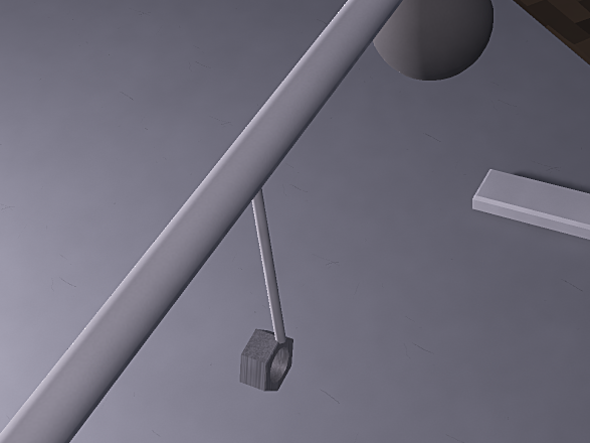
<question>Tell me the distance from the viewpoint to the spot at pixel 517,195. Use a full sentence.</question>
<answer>The spot at pixel 517,195 sits 31.1 inches from the camera.</answer>
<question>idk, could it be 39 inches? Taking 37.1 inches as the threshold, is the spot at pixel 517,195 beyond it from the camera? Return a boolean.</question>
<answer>False</answer>
